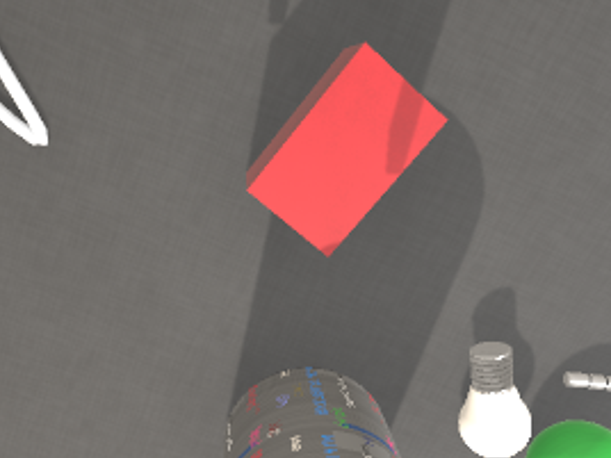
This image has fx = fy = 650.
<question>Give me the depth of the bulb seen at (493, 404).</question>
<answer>The bulb seen at (493, 404) sits about 270 mm away.</answer>
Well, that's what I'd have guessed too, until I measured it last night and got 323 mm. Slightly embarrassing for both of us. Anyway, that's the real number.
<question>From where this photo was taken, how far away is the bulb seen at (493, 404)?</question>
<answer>It's 323 mm away.</answer>
